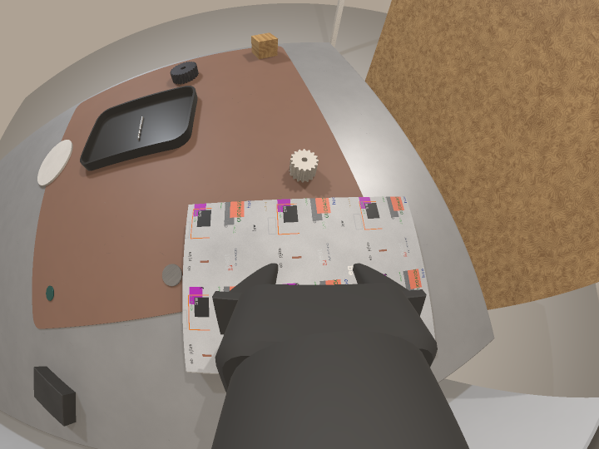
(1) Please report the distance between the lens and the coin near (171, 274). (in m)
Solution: 0.193 m
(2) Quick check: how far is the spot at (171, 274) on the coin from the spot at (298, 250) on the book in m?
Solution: 0.122 m
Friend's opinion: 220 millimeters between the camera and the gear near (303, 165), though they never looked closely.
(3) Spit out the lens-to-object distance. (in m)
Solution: 0.228 m
